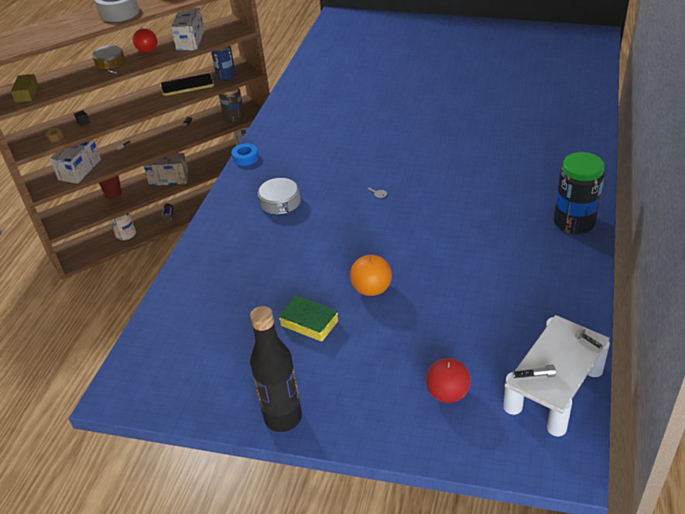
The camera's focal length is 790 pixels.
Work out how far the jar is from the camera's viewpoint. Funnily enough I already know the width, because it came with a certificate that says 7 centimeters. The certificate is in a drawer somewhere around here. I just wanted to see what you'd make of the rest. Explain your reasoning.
Actual span = 7.0 cm (as stated)
Edge pixels: (558, 189), (600, 196)
Apparent span = √((600 − 558)² + (196 − 189)²) = 43 px
Depth = focal length × actual span / apparent span = 790 × 7.0 / 43 = 128.6 cm
